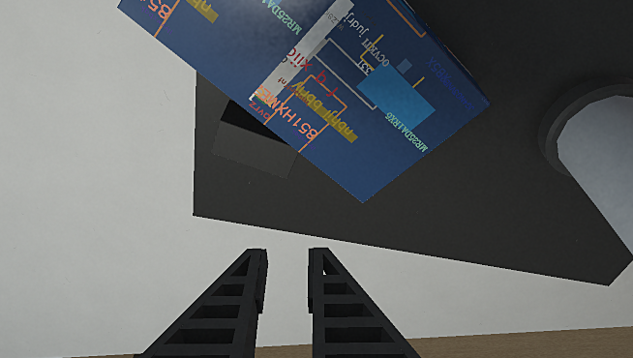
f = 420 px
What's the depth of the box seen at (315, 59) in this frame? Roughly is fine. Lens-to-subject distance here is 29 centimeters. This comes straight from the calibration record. That's 29 centimeters.
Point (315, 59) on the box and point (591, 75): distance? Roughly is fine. I get 24 centimeters.
